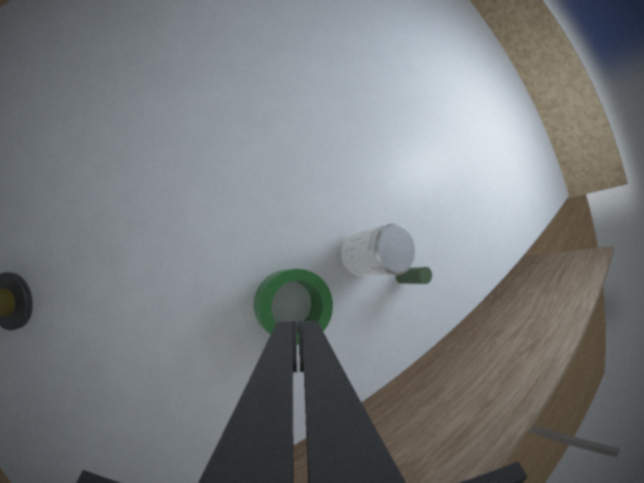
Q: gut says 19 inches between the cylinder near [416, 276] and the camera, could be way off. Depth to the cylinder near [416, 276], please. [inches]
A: 19.1 inches
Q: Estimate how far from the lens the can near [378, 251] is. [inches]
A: 15.7 inches
